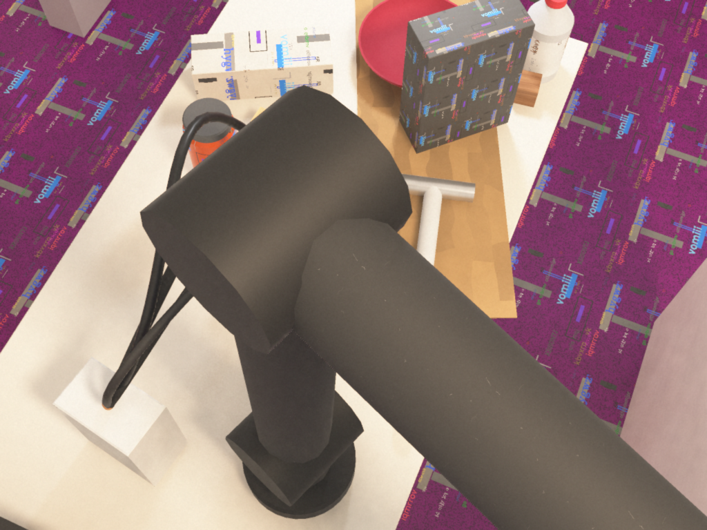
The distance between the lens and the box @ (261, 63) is 124 cm.
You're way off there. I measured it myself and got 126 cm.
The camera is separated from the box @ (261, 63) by 126 cm.
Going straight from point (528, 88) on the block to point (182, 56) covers 133 cm.
